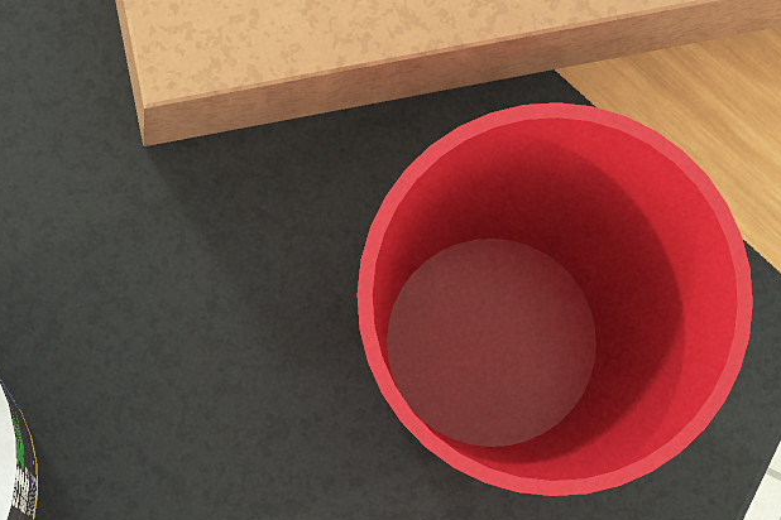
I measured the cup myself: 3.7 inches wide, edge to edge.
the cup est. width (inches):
3.7
